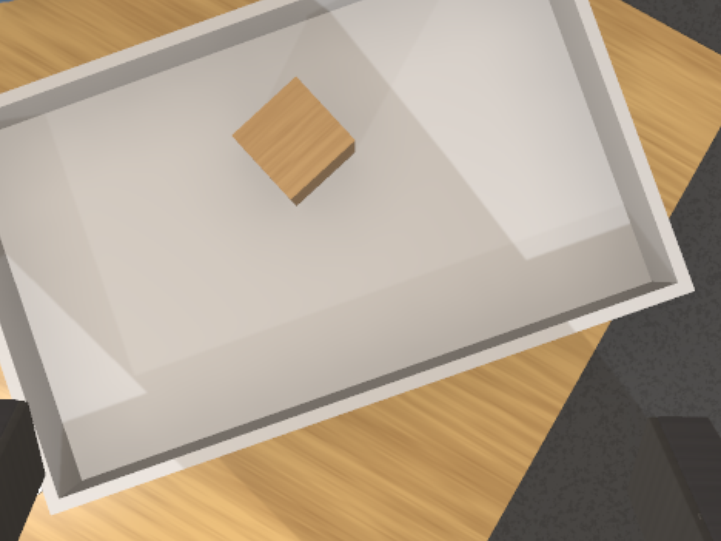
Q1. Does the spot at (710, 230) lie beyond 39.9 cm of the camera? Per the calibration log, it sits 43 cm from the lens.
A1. Yep

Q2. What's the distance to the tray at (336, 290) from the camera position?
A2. Approx. 42.1 cm

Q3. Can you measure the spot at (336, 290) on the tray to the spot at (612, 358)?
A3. Approx. 14.8 cm

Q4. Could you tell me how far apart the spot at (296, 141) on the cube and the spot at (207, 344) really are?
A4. Approx. 11.8 cm

